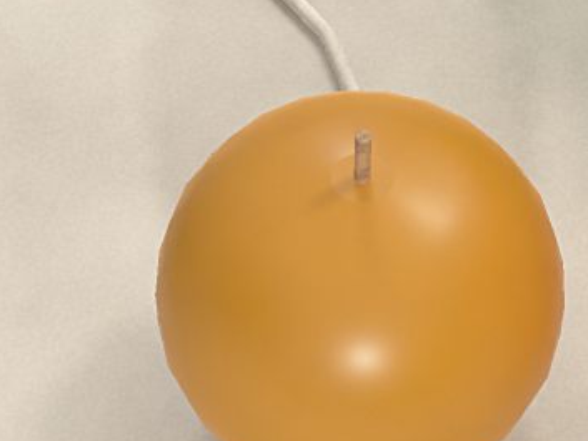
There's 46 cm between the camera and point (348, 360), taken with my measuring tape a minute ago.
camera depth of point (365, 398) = 46.3 cm
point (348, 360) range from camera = 46 cm
